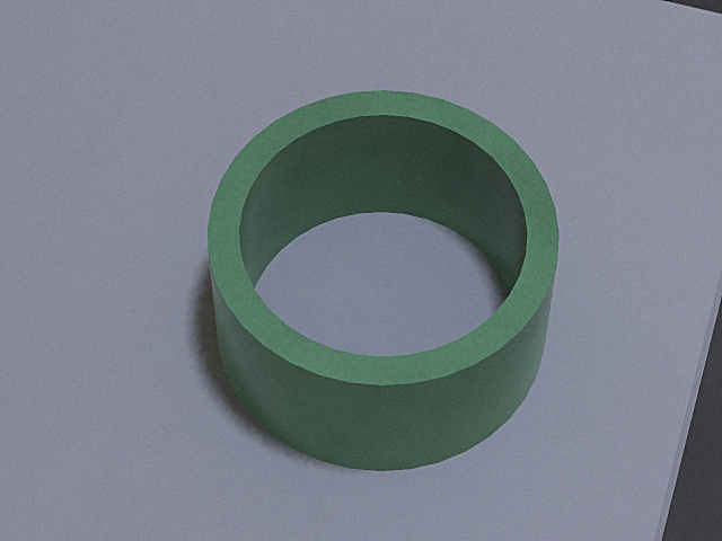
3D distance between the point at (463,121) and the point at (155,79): 11.4 cm
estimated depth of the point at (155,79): 65.3 cm
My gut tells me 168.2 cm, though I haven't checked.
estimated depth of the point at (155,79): 65.3 cm
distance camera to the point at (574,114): 64.7 cm
